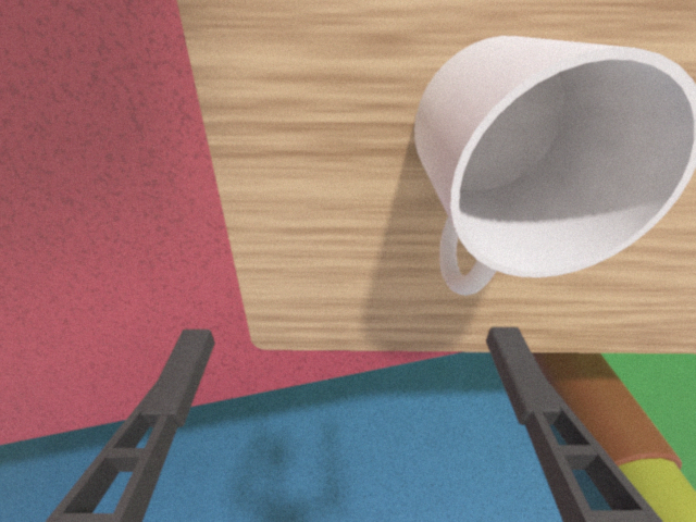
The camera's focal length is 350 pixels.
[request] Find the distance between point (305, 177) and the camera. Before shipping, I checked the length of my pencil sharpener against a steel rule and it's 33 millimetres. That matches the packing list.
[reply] 222 millimetres
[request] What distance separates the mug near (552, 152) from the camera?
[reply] 201 millimetres
